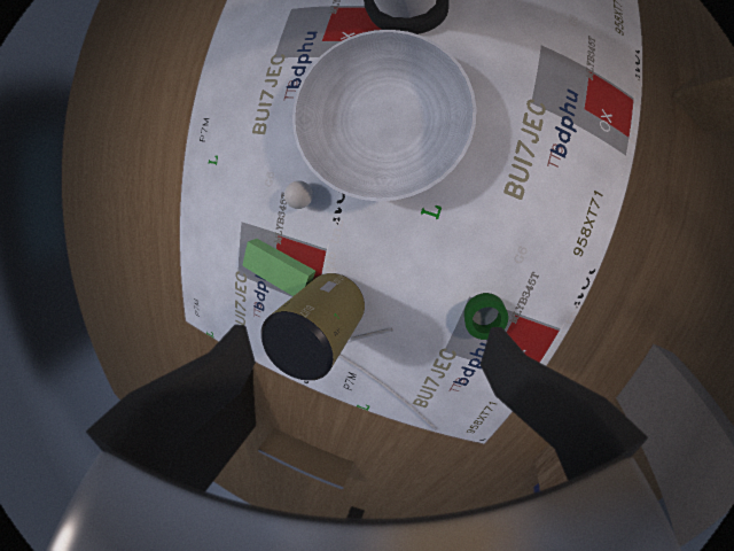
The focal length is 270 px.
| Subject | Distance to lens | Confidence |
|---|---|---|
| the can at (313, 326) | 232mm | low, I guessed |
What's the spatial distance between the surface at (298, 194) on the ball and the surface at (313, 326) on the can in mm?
Approx. 136 millimeters
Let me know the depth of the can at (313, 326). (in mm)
Approx. 212 millimeters
